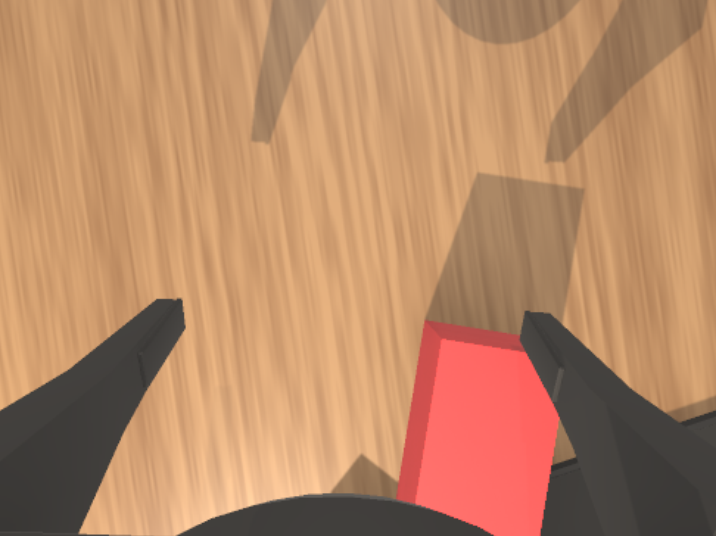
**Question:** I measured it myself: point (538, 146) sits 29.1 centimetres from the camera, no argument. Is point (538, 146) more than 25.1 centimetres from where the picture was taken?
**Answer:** yes

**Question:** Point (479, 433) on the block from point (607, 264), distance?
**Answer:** 13.6 centimetres

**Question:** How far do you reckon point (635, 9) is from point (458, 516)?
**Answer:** 29.2 centimetres

